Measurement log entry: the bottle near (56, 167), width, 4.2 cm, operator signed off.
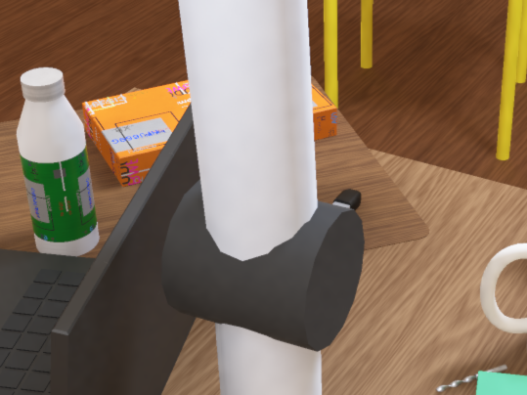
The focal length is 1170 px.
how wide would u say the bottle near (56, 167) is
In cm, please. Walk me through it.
Actual size = 4.2 cm (given)
No estimate is needed, so the answer is 4.2 cm.
